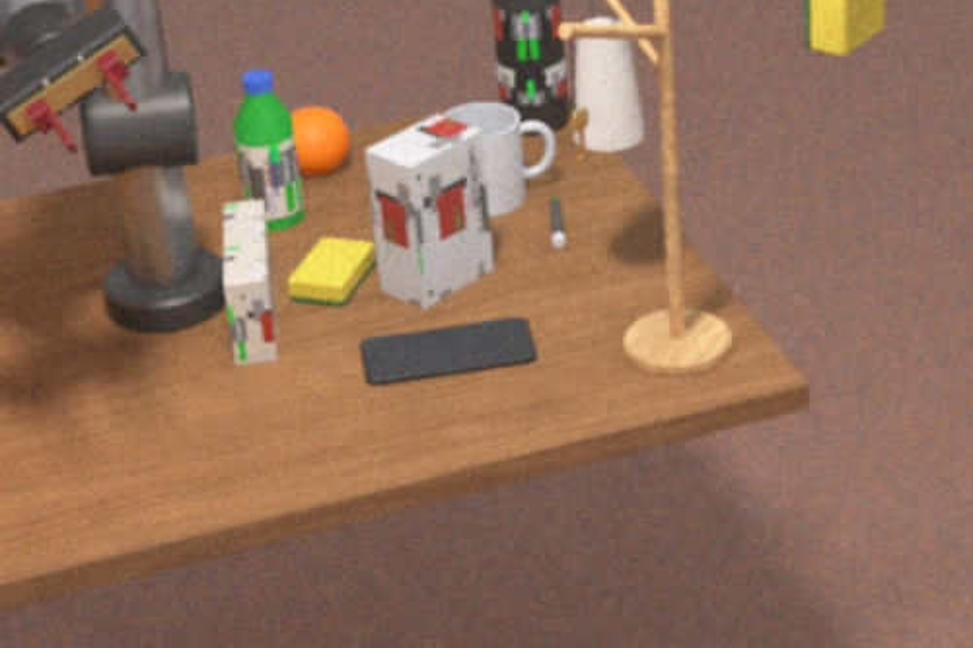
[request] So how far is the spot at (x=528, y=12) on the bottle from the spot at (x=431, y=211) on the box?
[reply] 1.2 ft
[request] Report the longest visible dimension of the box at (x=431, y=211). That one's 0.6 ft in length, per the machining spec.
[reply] 0.6 ft
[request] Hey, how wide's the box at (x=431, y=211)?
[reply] 0.4 ft
